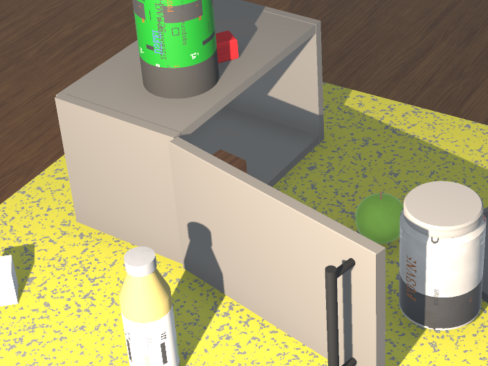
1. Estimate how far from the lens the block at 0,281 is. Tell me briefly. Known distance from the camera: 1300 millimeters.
The camera depth at the block at 0,281 is 1300 millimeters.
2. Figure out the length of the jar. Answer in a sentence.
The overall length of the jar works out to 160 millimeters.
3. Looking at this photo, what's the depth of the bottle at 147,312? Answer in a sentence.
Relative to the camera, the bottle at 147,312 sits at a depth of 1143 millimeters.
